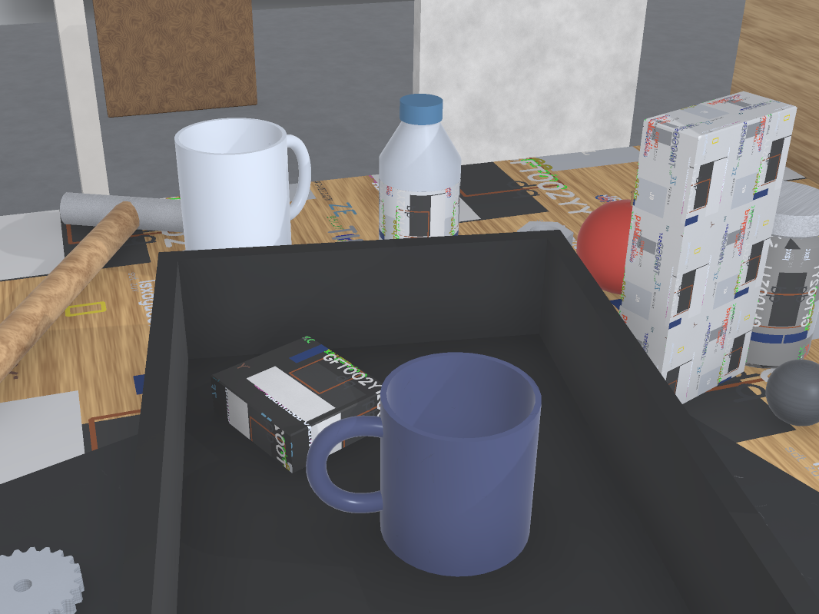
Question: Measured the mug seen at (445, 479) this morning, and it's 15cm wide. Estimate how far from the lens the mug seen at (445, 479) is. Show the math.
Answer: True size = 15.0 cm (your figure)
Edge pixels: (308, 450), (535, 471)
Apparent size = √((535 − 308)² + (471 − 450)²) = 228 px
Focal length ≈ 1030 px
Depth = focal length × true size ÷ apparent size = 1030 × 15.0 ÷ 228 = 67.8 cm
